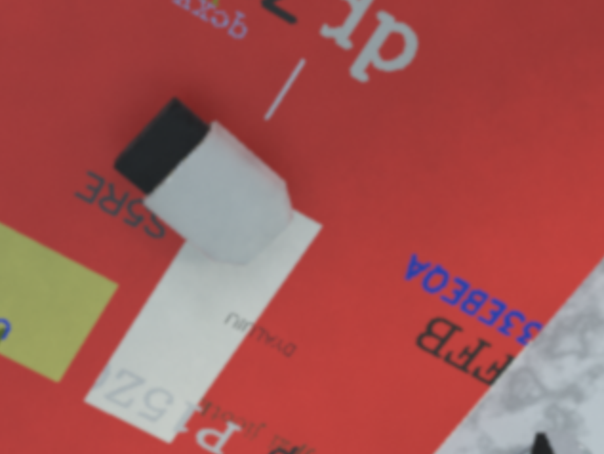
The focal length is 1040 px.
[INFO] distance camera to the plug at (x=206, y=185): 21.9 cm
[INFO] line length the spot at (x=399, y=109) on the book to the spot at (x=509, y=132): 2.5 cm
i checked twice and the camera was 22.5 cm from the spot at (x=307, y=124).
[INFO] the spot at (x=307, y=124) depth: 22.5 cm
